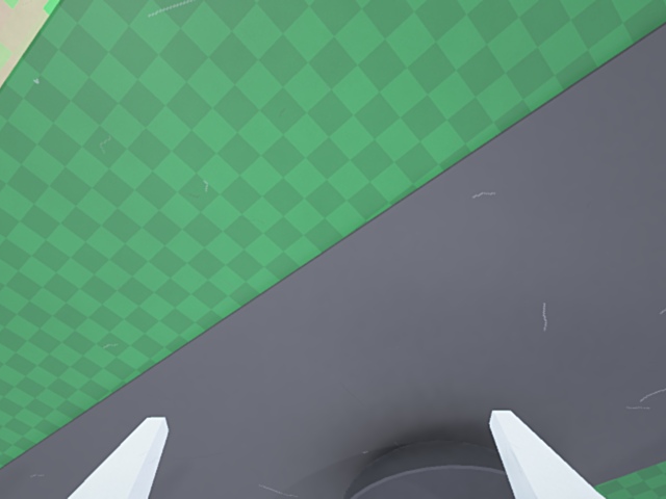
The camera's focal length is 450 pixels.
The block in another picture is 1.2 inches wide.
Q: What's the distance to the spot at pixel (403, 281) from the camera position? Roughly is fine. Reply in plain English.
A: 9 inches.
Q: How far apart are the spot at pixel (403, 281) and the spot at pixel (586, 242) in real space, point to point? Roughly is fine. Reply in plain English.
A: ~4 inches
